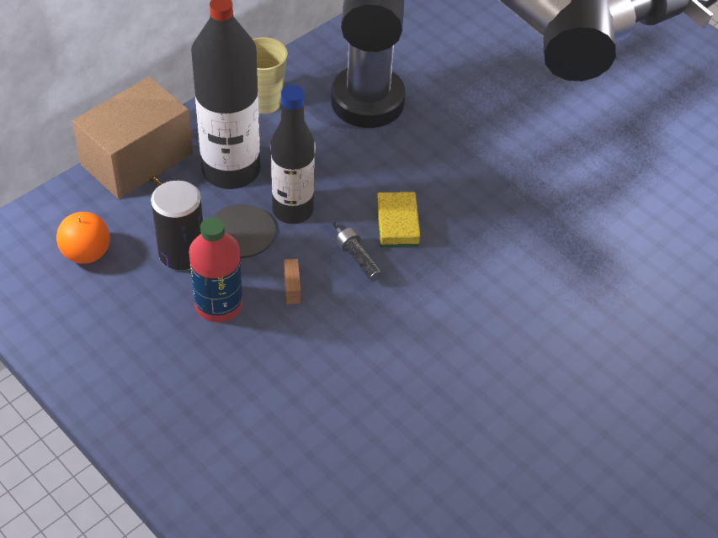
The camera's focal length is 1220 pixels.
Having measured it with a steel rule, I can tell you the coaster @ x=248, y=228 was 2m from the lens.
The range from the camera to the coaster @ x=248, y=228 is 2m.
